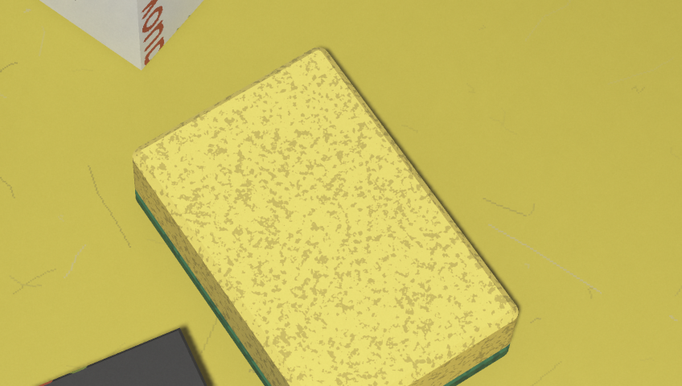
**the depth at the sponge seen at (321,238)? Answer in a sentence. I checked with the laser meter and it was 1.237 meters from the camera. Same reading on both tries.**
It's 1.237 meters away.

